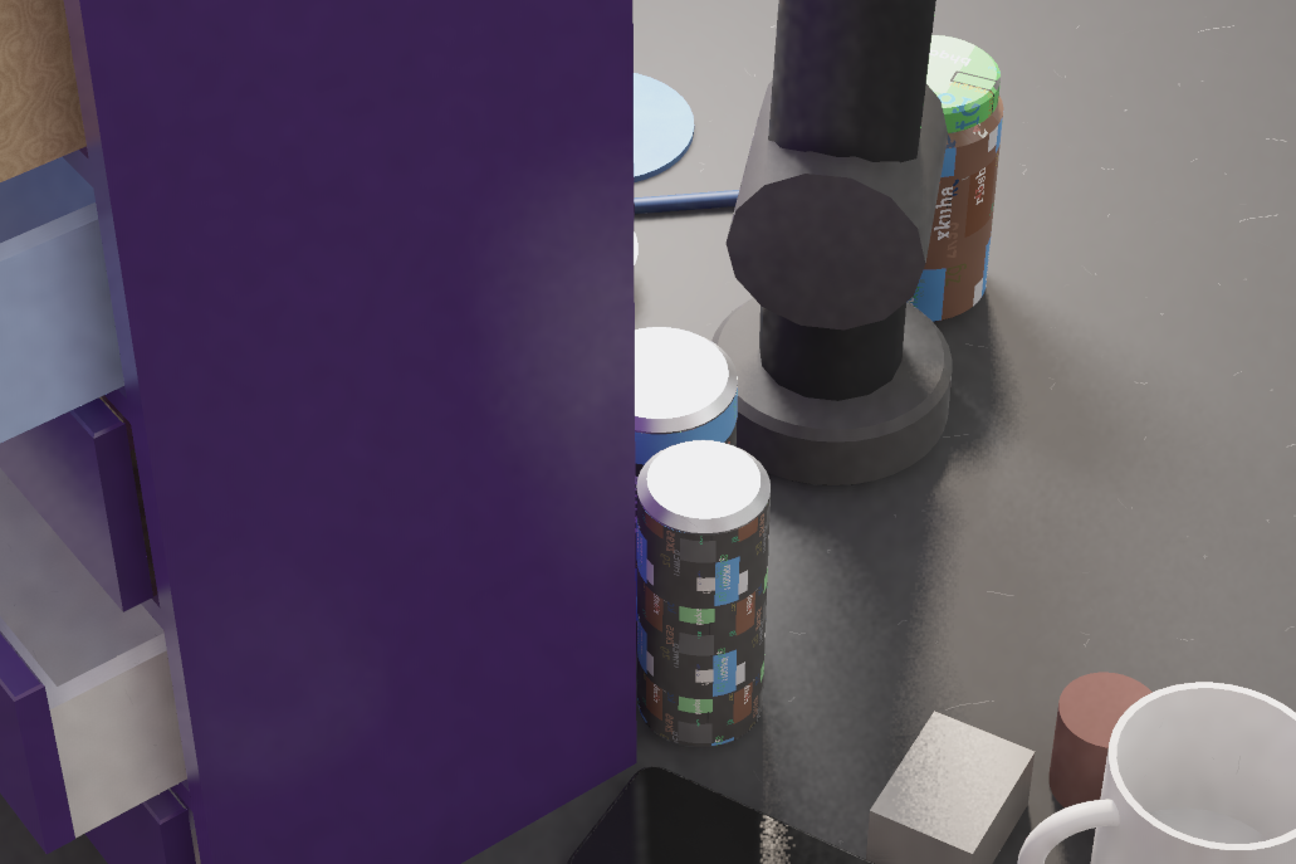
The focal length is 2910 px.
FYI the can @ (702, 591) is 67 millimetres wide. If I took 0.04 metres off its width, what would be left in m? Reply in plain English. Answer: It works out to 0.027 metres.
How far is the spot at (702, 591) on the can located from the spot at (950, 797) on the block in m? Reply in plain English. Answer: I get 0.167 metres.
